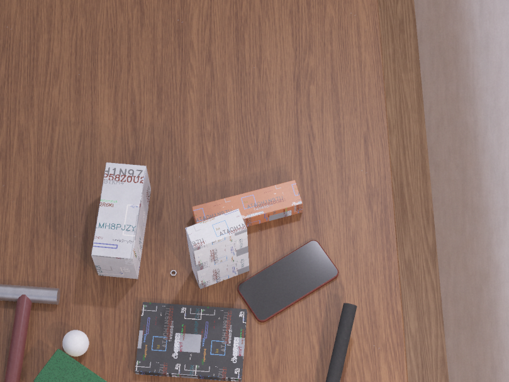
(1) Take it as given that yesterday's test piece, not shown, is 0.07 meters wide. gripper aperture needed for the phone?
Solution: 0.08 meters
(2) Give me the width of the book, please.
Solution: 0.12 meters
